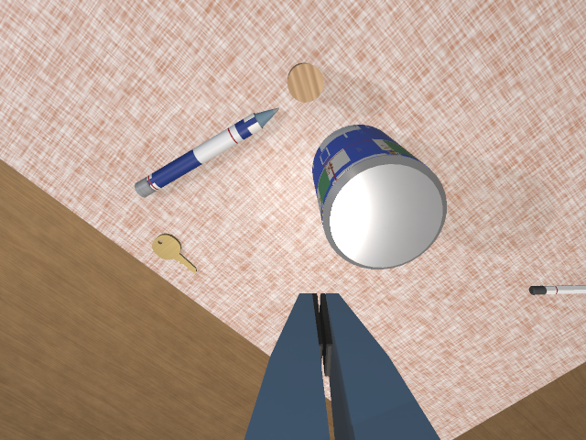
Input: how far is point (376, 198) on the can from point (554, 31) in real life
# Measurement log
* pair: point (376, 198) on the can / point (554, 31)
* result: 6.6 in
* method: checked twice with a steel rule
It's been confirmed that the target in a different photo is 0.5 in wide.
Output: 6.6 in.
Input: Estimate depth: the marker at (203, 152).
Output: Roughly 9.4 in.
